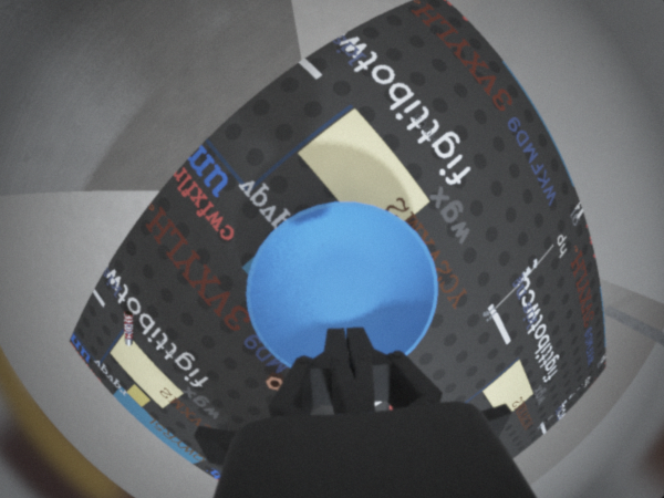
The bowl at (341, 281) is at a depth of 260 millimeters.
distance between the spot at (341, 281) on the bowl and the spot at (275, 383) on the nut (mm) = 155
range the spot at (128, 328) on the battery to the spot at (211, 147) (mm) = 256
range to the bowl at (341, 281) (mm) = 260
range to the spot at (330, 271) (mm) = 258
